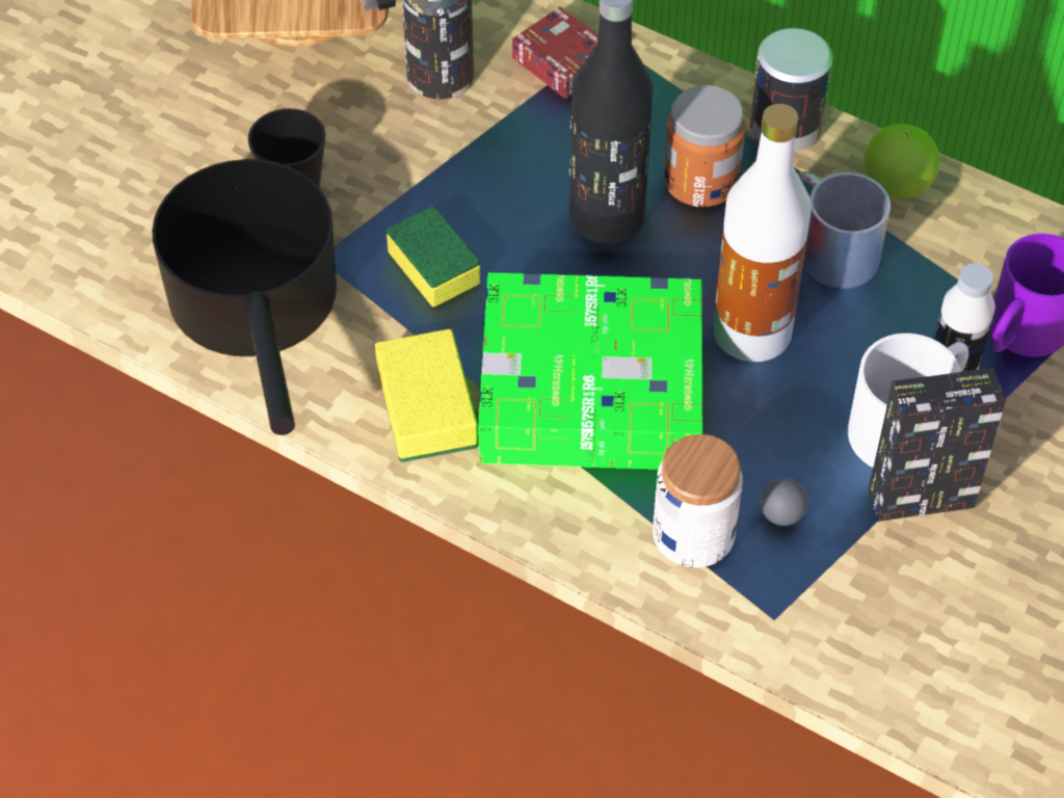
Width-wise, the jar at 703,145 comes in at 8 centimeters.
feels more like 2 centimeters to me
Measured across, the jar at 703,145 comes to 8 centimeters.
